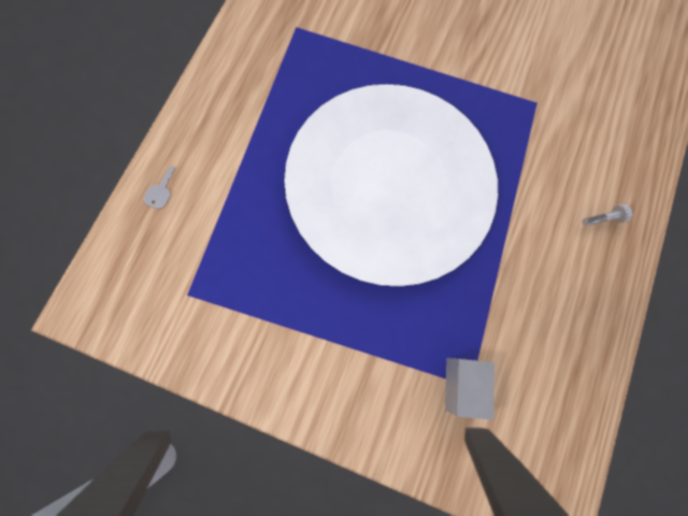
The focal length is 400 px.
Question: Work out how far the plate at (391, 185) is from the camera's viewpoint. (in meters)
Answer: 0.413

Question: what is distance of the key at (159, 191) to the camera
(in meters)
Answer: 0.399

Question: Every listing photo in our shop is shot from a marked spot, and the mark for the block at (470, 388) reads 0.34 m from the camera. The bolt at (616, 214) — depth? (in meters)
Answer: 0.405

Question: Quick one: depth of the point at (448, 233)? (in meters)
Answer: 0.394

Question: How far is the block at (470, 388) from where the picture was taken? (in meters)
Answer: 0.34

